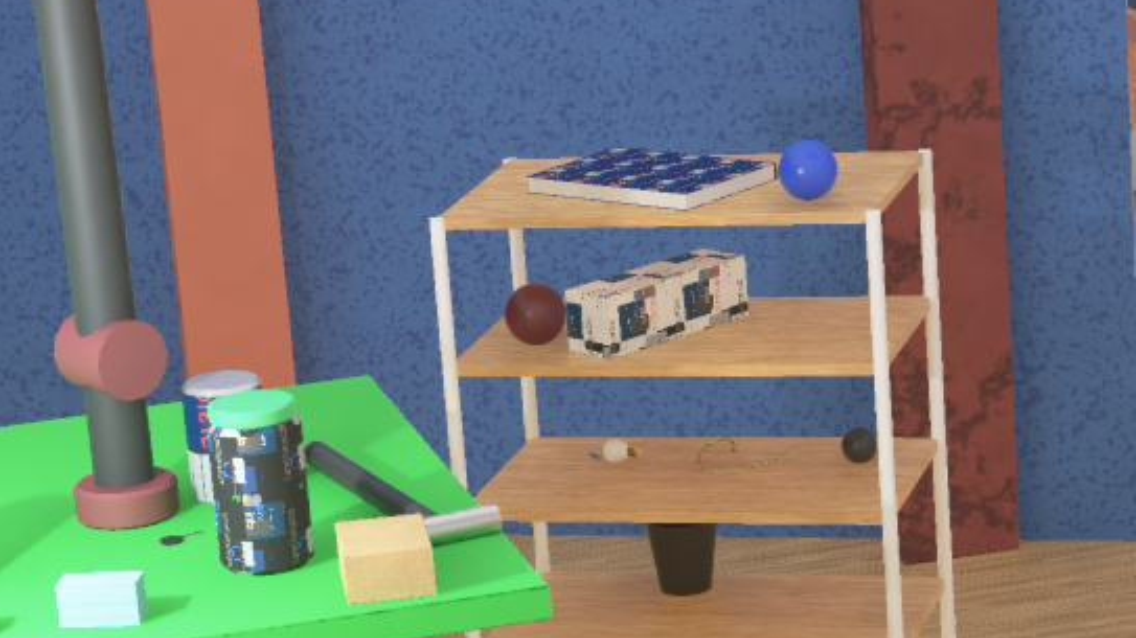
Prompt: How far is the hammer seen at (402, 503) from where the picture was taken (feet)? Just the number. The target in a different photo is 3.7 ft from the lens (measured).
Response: 11.9

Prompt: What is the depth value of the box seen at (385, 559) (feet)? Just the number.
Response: 11.2

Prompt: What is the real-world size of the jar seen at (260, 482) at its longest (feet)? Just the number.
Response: 0.5

